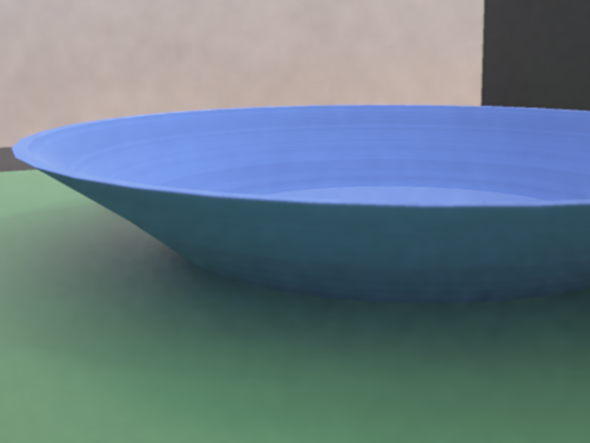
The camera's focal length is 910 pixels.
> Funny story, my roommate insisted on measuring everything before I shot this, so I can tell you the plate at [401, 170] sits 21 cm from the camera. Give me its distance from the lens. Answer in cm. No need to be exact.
21 cm.
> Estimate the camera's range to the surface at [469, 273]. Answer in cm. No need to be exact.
About 12 cm.
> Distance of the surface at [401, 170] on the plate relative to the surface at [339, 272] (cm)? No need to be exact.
About 9 cm.
